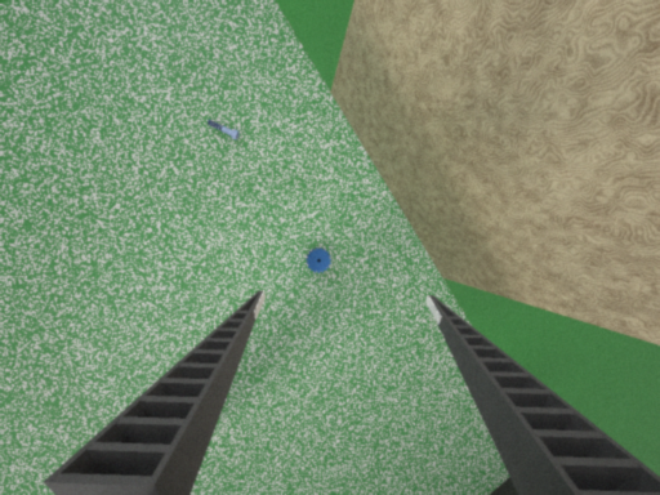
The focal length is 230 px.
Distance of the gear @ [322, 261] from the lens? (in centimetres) 35.2
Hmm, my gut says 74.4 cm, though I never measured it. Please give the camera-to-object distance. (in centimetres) 35.2
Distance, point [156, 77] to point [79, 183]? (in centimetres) 17.6
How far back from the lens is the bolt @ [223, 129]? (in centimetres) 32.6
